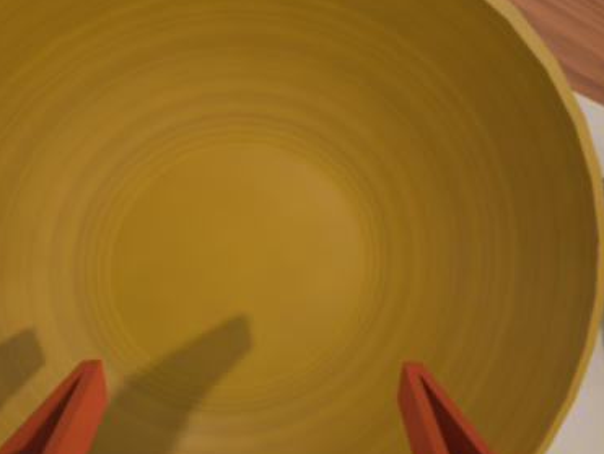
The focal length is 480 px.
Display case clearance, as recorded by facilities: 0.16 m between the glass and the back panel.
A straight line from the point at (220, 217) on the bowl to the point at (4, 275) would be 0.059 m long.
